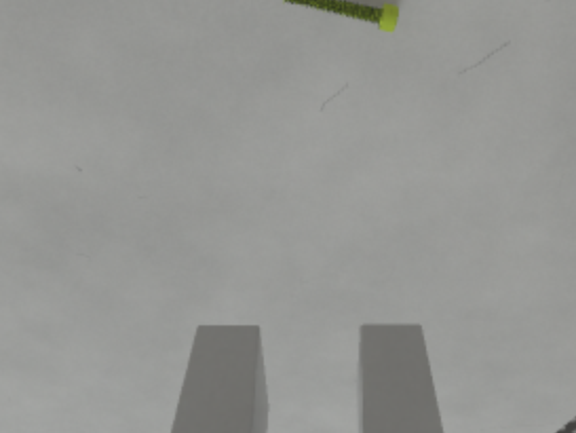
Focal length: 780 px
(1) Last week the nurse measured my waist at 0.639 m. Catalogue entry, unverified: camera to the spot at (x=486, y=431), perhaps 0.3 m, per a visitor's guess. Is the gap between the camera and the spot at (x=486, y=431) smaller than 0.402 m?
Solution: yes
